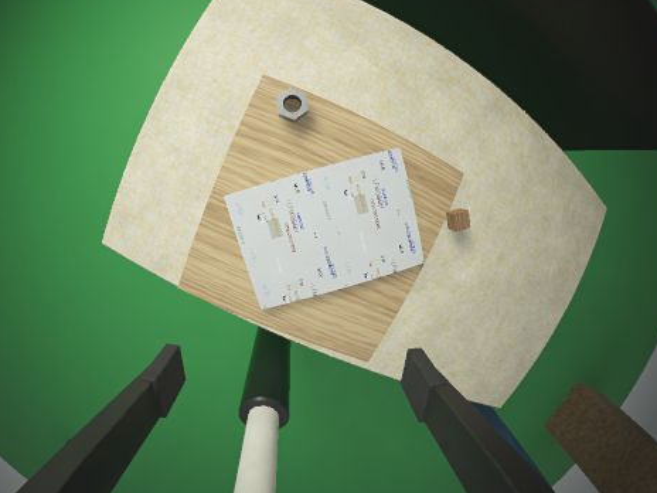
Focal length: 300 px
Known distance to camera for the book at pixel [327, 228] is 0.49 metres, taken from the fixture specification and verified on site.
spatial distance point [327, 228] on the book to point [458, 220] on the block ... 0.232 metres.
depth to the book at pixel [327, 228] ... 0.49 metres.
